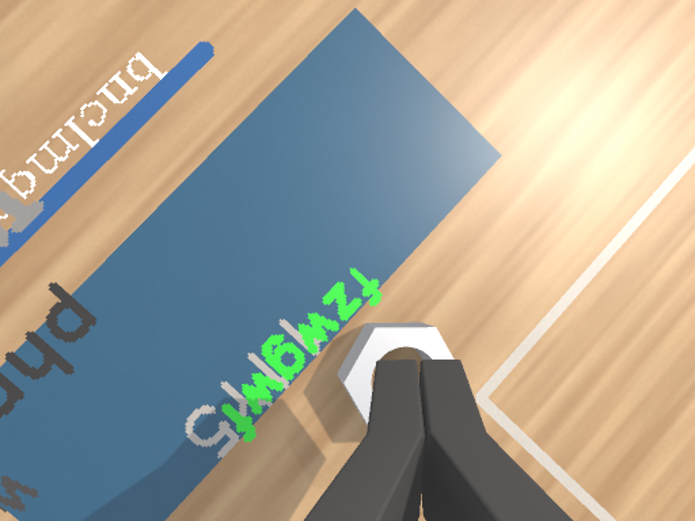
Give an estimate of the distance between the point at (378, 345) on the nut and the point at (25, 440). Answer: ~8.7cm
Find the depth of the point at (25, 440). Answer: ~15.6cm
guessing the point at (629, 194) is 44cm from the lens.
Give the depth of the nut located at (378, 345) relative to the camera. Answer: ~15.4cm
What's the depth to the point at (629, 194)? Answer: ~17.8cm
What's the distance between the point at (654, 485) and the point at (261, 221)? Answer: ~12.8cm
